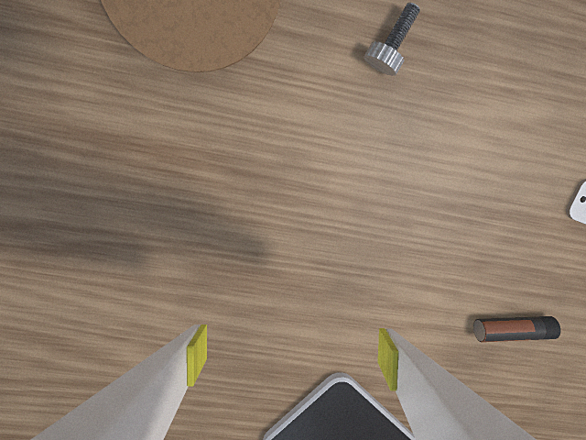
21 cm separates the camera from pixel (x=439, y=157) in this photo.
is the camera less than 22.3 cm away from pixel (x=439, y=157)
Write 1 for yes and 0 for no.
1
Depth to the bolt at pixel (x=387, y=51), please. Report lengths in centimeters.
17.8
